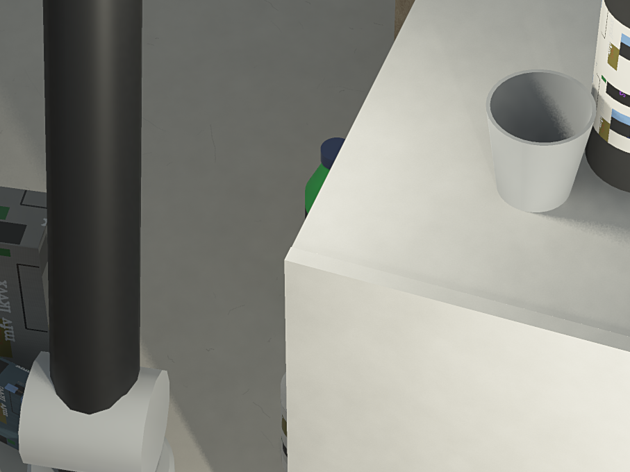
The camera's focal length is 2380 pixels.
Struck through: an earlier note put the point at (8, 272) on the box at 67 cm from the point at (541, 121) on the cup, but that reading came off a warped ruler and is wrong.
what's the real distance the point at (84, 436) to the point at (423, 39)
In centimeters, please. 45
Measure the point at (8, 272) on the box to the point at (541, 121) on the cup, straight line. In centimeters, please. 55
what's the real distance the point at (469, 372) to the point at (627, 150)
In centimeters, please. 20
